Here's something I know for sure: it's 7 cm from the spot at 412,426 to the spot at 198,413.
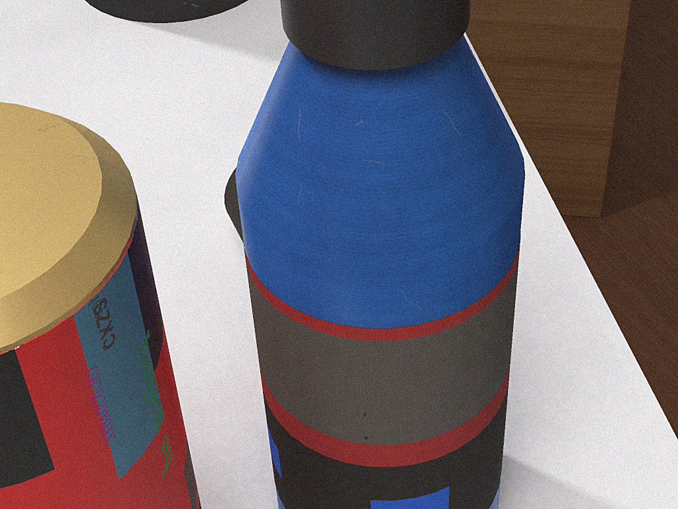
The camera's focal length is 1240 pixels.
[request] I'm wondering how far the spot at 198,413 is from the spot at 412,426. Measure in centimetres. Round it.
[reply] 7 cm
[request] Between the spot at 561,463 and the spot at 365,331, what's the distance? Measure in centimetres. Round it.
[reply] Approx. 8 cm
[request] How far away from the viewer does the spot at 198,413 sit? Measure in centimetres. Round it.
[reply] Approx. 23 cm
